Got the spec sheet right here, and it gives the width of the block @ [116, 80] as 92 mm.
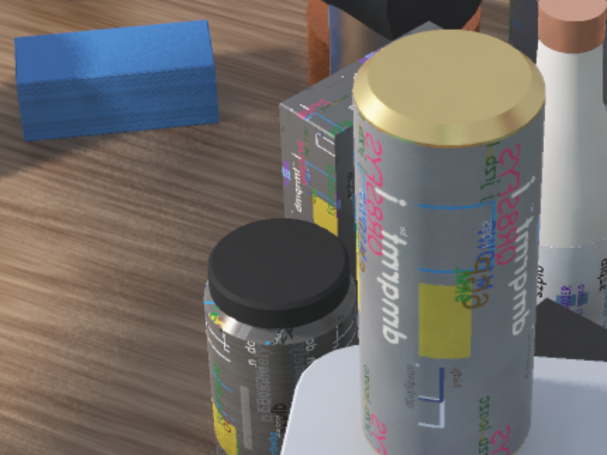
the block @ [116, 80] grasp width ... 92 mm
